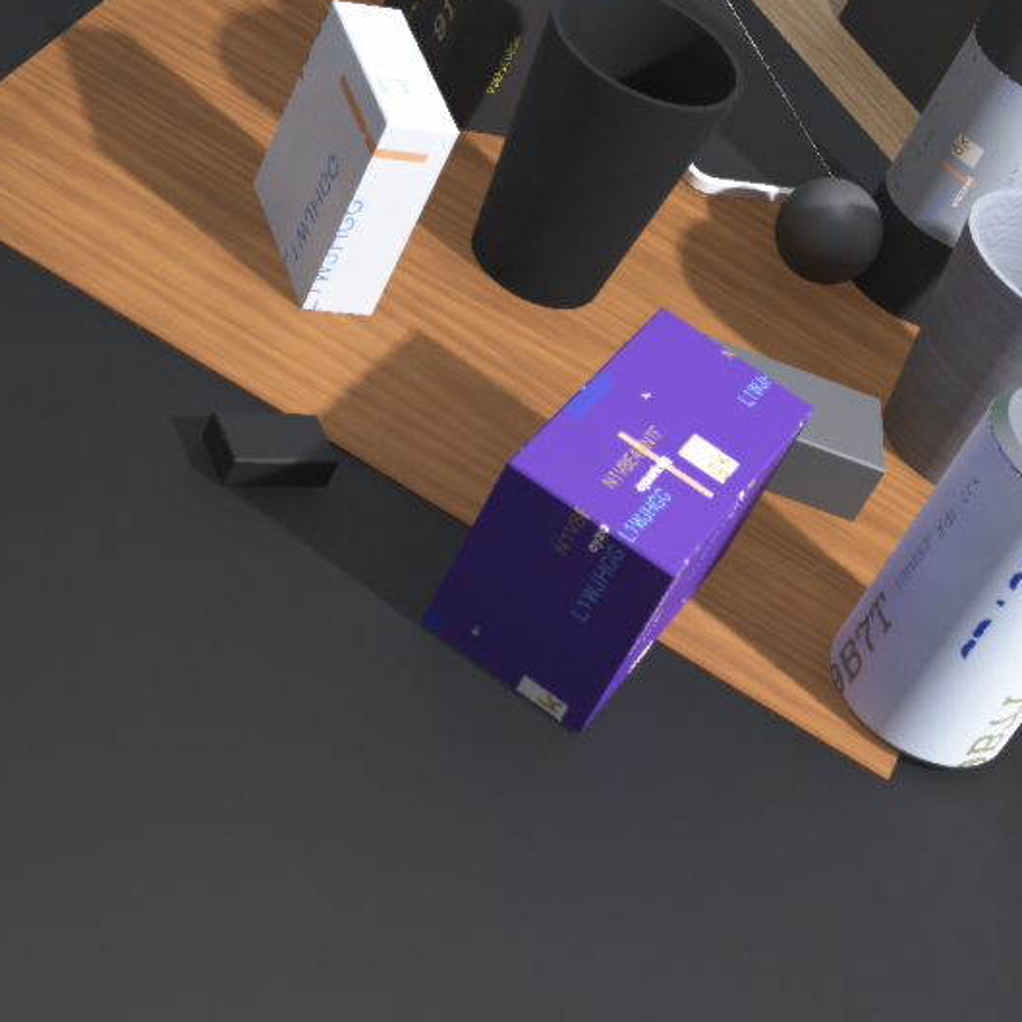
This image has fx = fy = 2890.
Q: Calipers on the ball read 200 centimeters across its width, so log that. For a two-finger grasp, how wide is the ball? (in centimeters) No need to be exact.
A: I think there's been a mix-up: it looks like 4 centimeters, not 200 centimeters.
